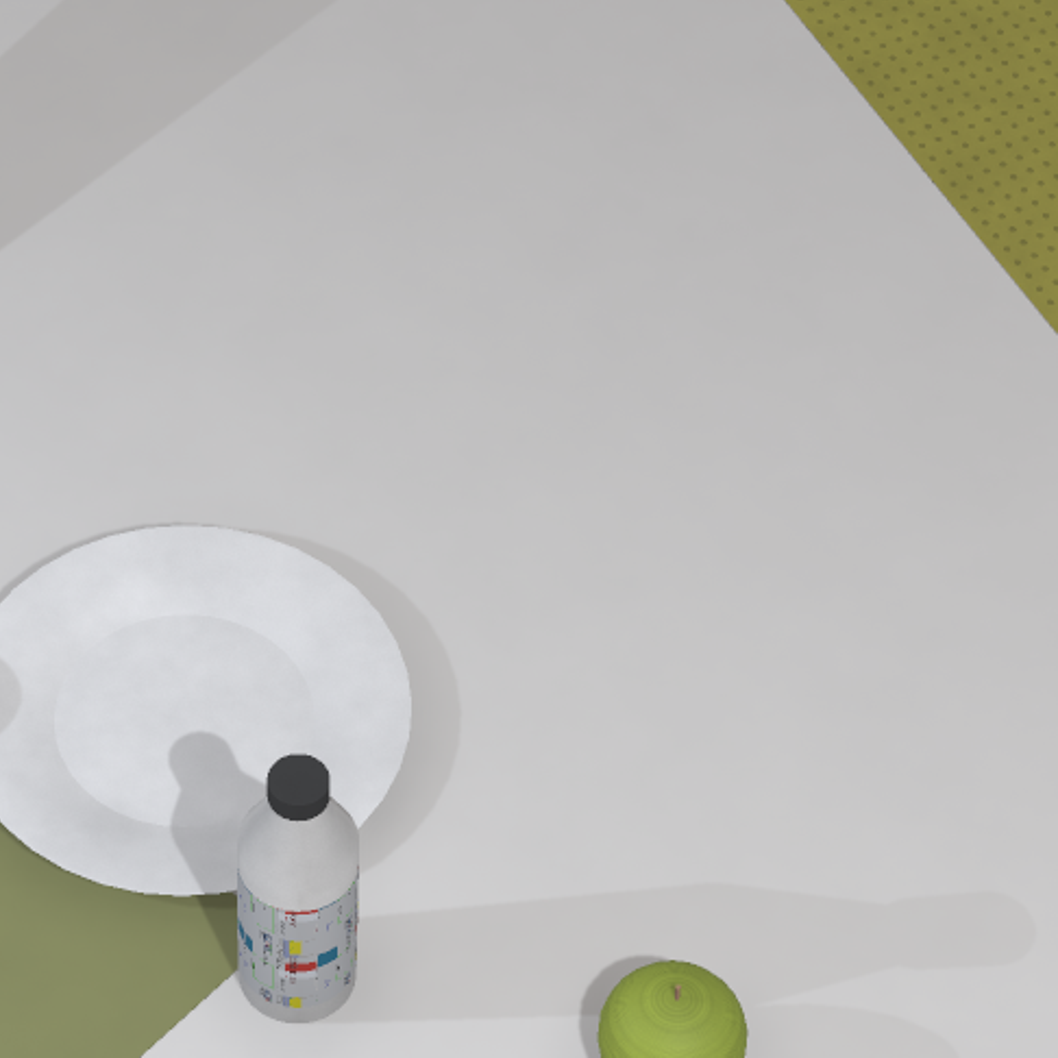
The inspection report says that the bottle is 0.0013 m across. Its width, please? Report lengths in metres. That 0.0013 m doesn't fit this picture. I'd estimate 0.06 m.
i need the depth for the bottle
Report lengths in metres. 2.27 m
